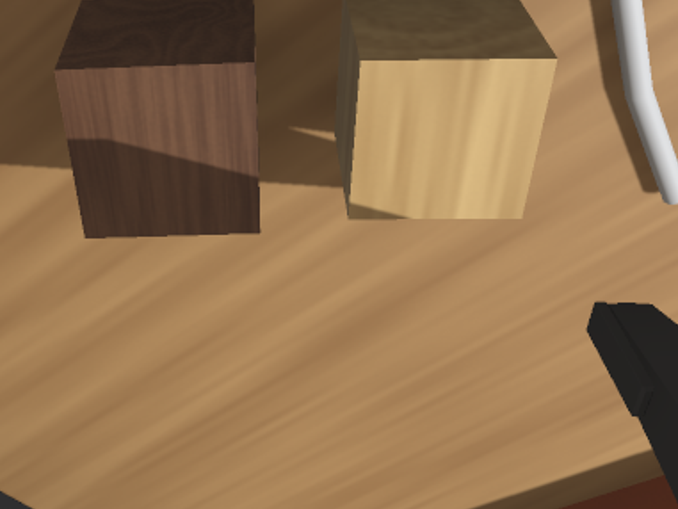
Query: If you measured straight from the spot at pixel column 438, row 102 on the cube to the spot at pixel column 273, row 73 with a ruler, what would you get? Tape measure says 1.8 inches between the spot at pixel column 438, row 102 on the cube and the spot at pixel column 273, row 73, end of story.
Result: 1.8 inches
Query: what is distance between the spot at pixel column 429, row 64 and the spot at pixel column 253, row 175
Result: 1.5 inches
